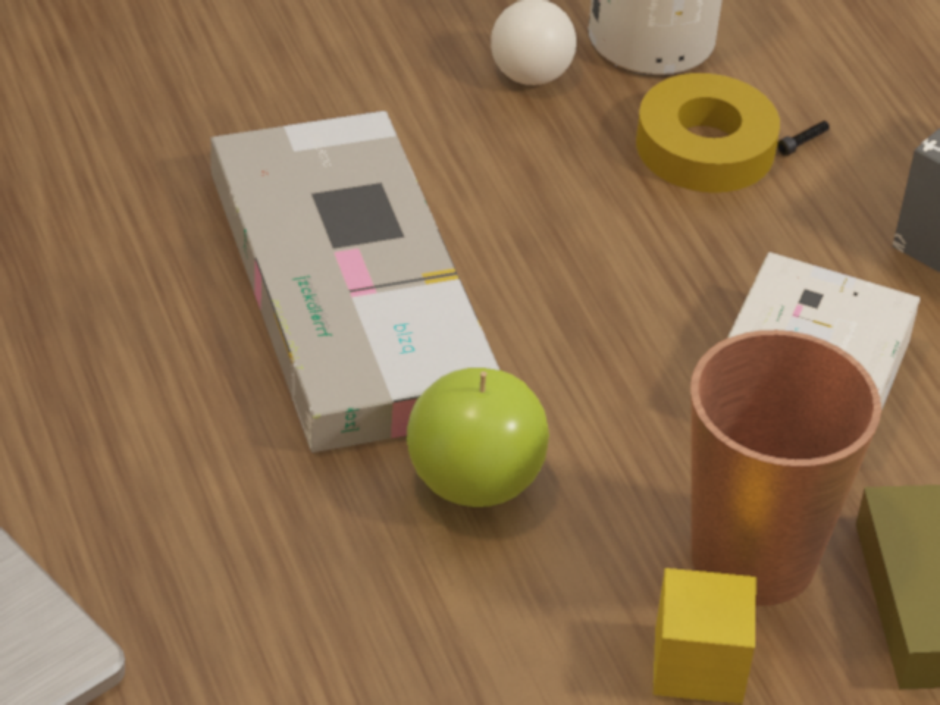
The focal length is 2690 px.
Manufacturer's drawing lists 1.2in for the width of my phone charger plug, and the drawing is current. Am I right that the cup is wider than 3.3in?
No.
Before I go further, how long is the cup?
4.2in.
